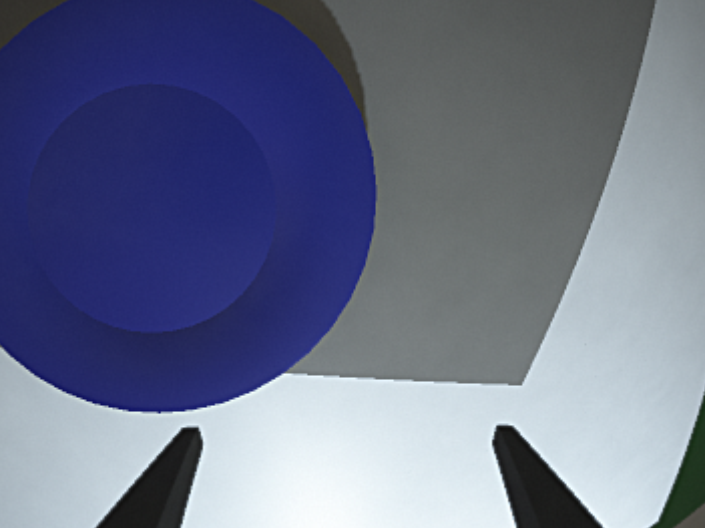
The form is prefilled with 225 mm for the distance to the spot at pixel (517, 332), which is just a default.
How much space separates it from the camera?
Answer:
Somewhere near 300 mm.
